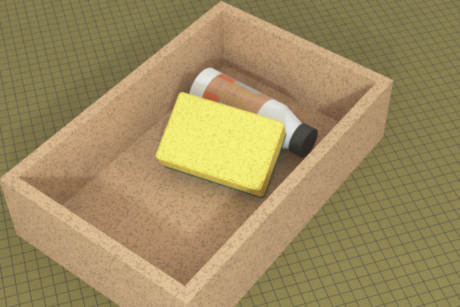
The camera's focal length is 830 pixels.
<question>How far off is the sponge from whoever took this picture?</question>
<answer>Around 0.745 m.</answer>
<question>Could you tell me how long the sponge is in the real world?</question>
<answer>I'd put the sponge at 0.105 m.</answer>
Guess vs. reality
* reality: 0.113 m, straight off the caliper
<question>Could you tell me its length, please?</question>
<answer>The answer is 0.113 m.</answer>
